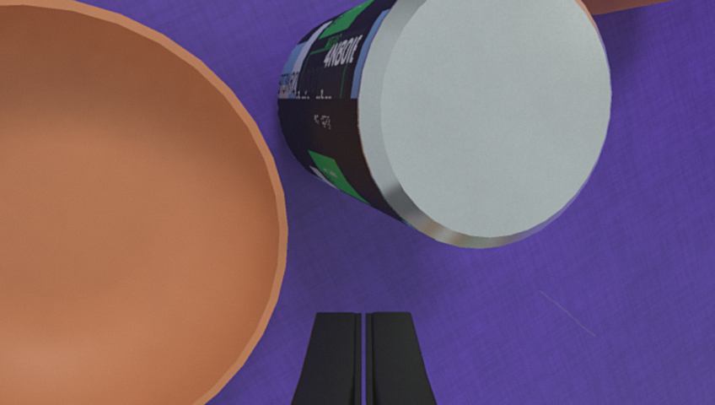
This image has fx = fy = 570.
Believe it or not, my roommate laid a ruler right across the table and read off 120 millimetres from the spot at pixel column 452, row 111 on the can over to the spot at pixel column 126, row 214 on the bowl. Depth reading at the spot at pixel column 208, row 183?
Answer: The depth is 187 millimetres.
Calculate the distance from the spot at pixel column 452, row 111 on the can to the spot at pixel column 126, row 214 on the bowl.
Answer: That's given as 120 millimetres.
